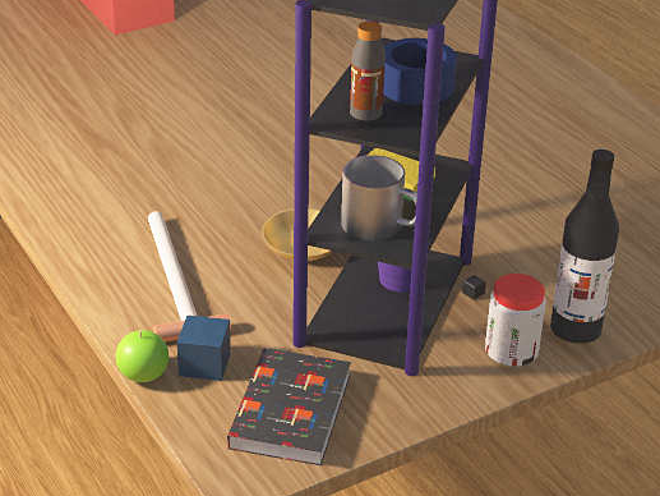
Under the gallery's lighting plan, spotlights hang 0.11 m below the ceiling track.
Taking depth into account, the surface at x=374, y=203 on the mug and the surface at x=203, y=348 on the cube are 0.31 m apart.
